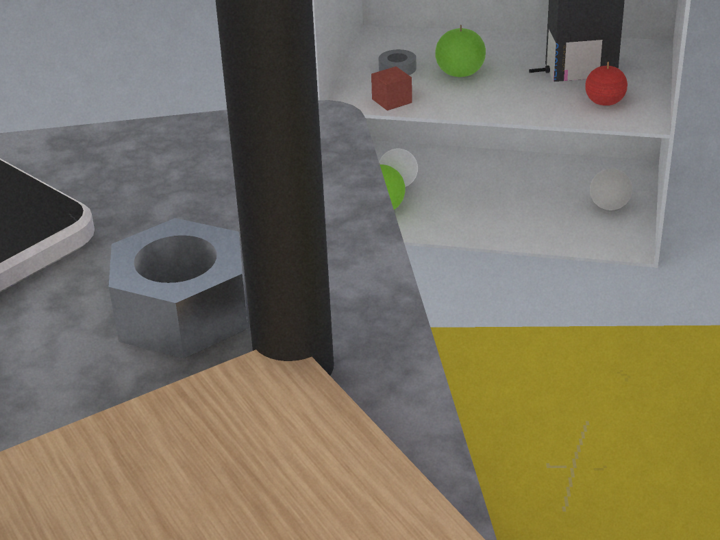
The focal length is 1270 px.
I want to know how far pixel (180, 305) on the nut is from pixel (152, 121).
Estimated: 123mm.
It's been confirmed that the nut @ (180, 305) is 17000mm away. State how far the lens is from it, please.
It looks closer to 297mm, so I'd double-check that 17000mm.
